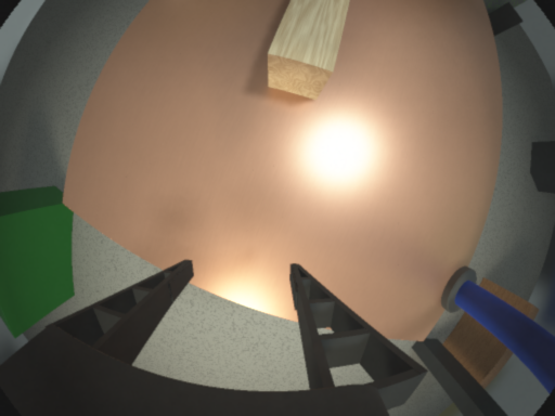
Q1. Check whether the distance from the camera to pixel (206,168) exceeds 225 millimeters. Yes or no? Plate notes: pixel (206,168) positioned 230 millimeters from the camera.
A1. Yes.

